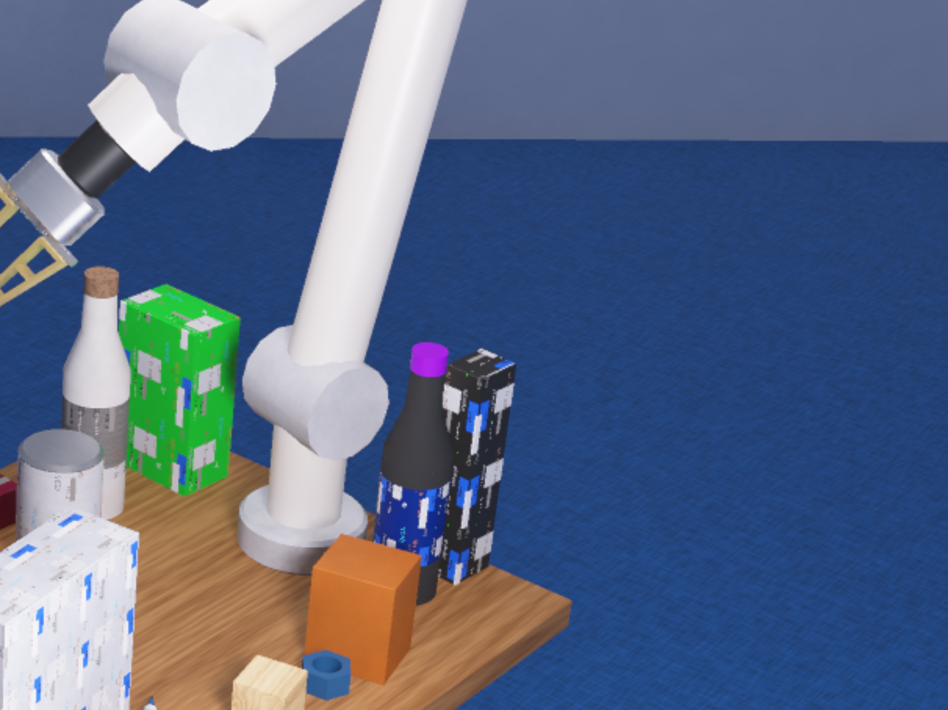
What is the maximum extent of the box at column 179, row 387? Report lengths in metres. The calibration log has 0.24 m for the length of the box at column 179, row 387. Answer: 0.24 m
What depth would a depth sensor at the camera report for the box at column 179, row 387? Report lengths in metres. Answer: 2.84 m
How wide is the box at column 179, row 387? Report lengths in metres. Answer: 0.13 m
